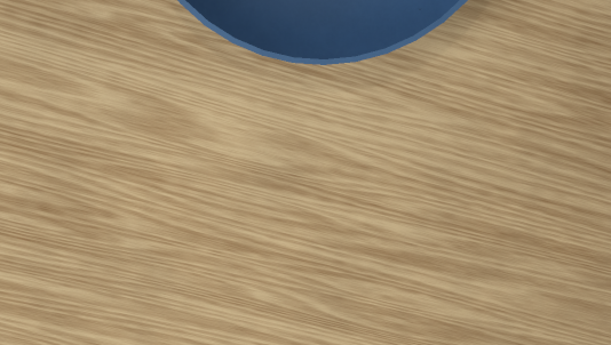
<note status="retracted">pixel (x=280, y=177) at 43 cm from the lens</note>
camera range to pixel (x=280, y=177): 48 cm
